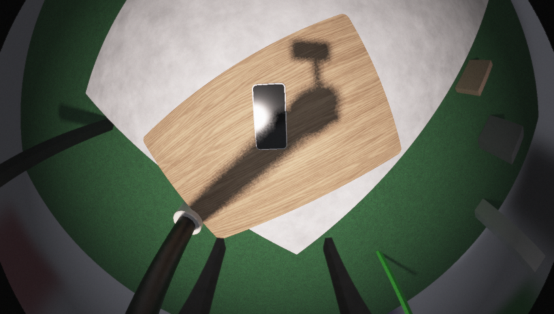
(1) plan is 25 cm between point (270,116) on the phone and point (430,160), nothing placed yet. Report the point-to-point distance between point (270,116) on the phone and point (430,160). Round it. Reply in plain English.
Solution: Close to 160 cm.
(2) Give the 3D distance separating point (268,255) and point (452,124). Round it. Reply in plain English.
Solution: Straight line: 209 cm.
